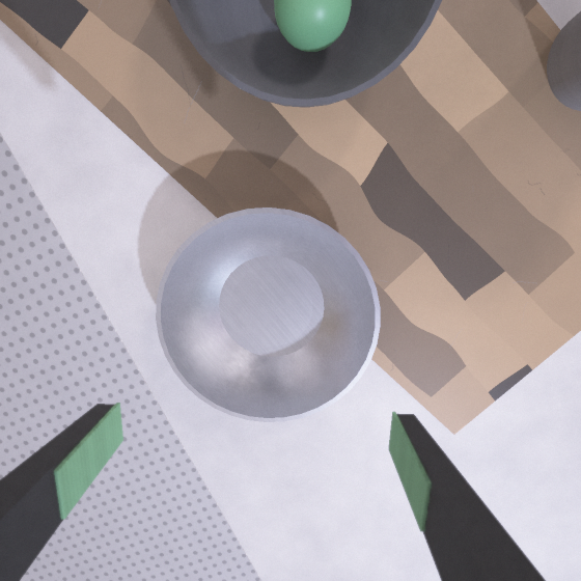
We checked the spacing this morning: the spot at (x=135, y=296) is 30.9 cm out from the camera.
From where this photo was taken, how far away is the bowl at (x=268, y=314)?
30.4 cm

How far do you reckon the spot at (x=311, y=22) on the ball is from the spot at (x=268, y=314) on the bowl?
21 cm

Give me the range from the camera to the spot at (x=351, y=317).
28.4 cm

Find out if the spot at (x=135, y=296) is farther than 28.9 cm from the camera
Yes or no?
Yes

